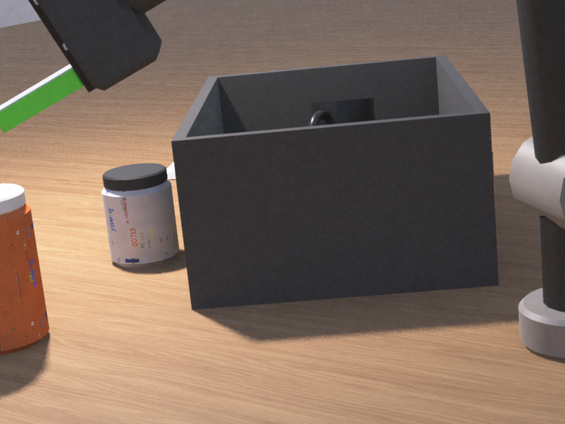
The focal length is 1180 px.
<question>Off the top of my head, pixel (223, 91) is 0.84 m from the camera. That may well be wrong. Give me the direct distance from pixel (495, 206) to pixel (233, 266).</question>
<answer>Roughly 0.406 m.</answer>
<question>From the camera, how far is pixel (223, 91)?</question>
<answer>Roughly 1.49 m.</answer>
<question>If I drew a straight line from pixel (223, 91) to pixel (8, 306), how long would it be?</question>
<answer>Roughly 0.513 m.</answer>
